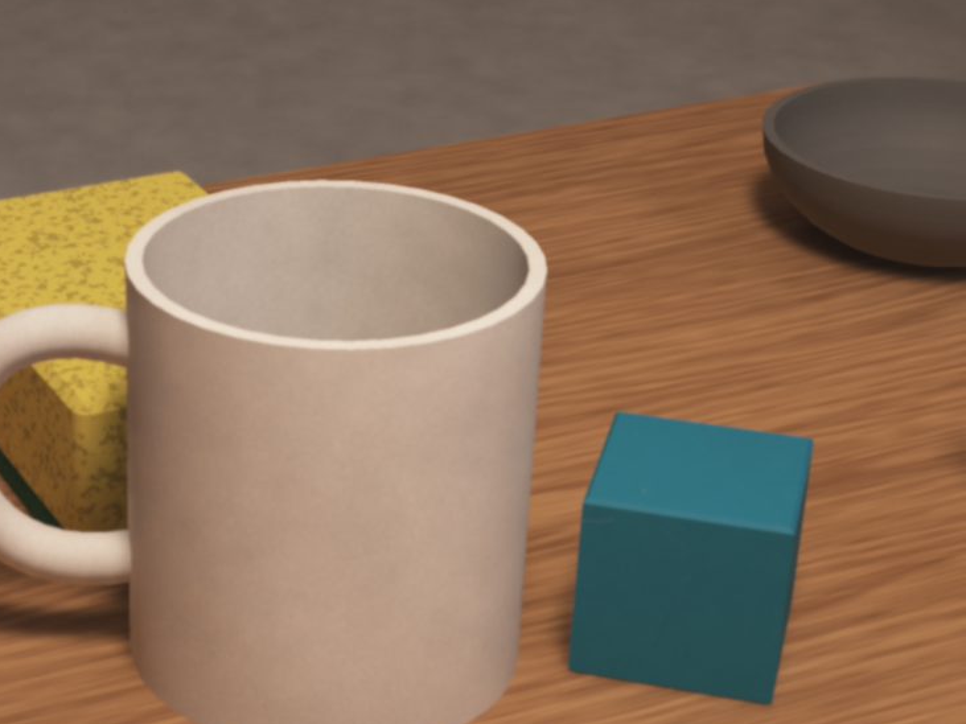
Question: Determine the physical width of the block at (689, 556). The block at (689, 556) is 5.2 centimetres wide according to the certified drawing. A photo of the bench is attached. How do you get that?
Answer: Real size = 5.2 cm (from the question)
No estimate is needed, so the answer is 5.2 cm.
